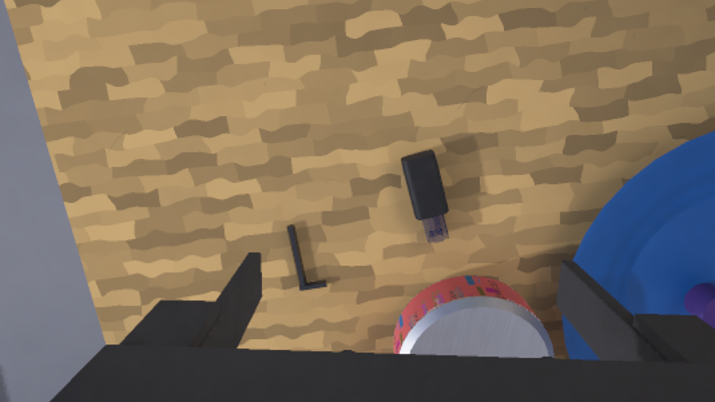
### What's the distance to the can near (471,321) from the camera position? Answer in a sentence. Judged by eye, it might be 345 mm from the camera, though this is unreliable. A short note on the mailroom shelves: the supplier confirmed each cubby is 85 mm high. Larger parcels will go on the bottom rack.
The depth is 260 mm.

